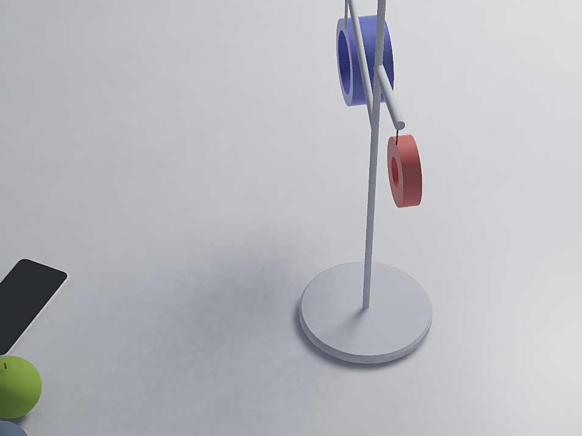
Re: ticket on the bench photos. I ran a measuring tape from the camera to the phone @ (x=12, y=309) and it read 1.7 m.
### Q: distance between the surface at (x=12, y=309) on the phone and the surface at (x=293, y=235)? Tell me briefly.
0.37 m

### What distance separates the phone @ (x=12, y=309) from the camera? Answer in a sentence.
No need to estimate: it's 1.7 m.

